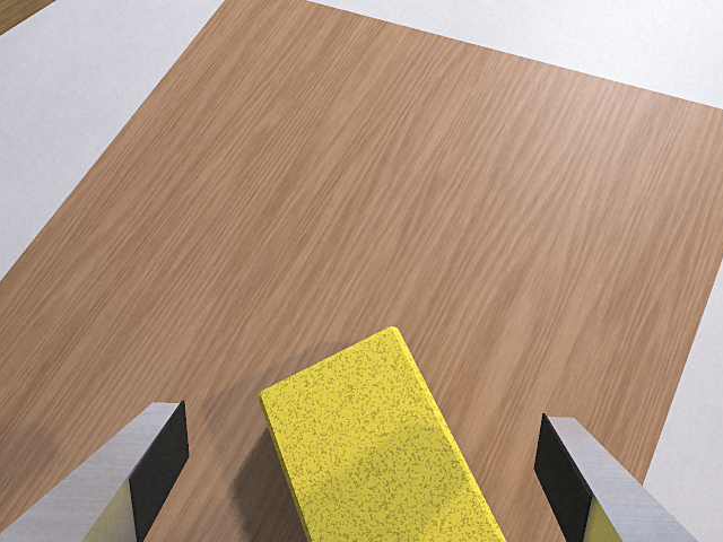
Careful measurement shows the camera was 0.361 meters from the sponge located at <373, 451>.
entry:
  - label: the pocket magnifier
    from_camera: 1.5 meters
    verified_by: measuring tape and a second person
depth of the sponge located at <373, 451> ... 0.361 meters
